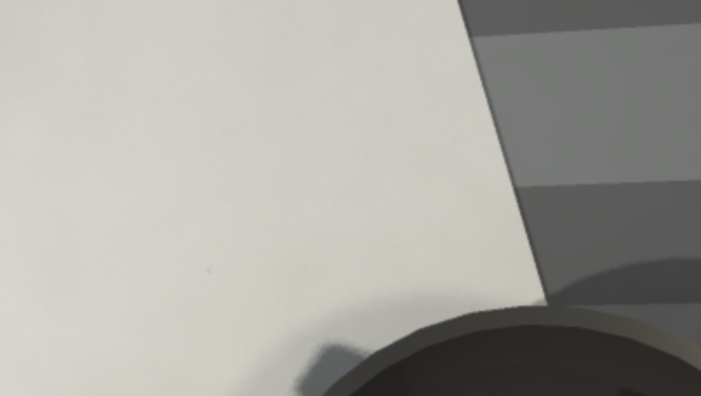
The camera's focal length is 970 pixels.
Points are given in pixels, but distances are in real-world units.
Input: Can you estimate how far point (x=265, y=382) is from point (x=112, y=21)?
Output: about 3 inches
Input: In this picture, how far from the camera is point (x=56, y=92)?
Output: about 7.5 inches
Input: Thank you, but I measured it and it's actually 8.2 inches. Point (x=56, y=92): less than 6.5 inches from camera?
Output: no
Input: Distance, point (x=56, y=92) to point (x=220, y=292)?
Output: about 2.2 inches
